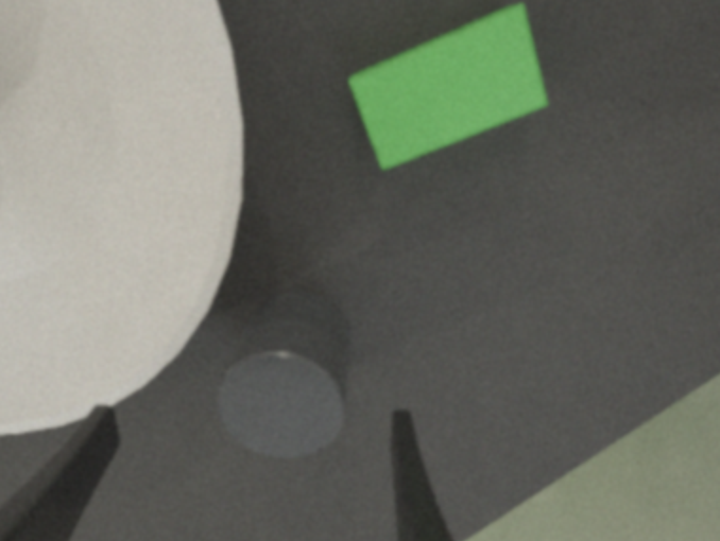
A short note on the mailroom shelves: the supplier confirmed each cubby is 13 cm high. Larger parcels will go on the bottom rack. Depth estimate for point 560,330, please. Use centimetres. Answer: 15 cm
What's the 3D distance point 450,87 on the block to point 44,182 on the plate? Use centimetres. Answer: 10 cm
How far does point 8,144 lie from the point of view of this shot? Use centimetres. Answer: 13 cm
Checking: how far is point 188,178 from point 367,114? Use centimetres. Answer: 4 cm
